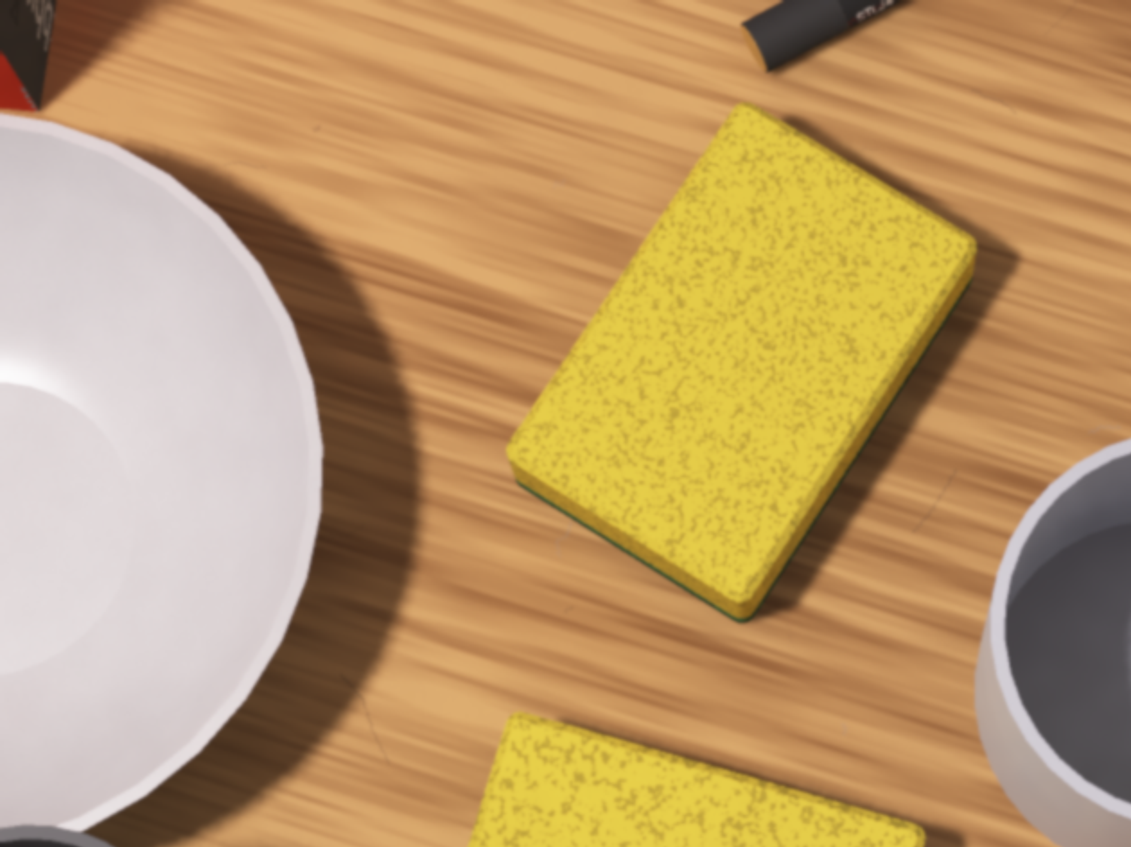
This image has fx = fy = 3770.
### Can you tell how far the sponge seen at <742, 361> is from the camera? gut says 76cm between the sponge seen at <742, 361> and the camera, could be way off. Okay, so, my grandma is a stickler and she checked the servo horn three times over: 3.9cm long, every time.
Roughly 90.3cm.

